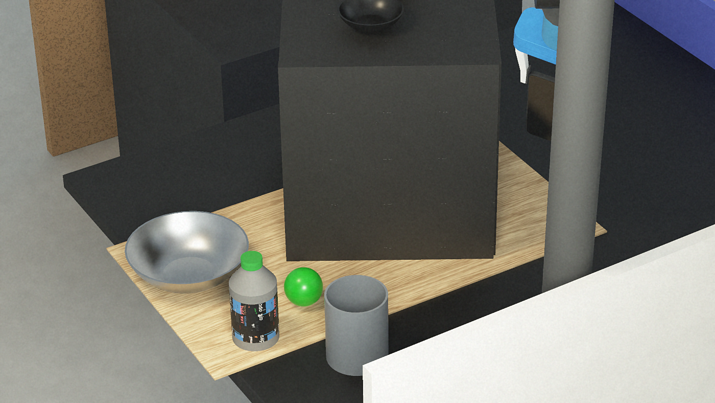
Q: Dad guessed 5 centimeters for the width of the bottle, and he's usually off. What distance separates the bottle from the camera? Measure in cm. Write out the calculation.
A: Actual size ≈ 6.6 cm
Opposite edges: (230, 302), (277, 299)
Apparent size = √((277 - 230)² + (302 - 299)²) = 47 px
Focal length ≈ 2000 px
Distance from the camera = focal length × actual size / apparent size = 2000 × 6.6 / 47 = 280.9 cm
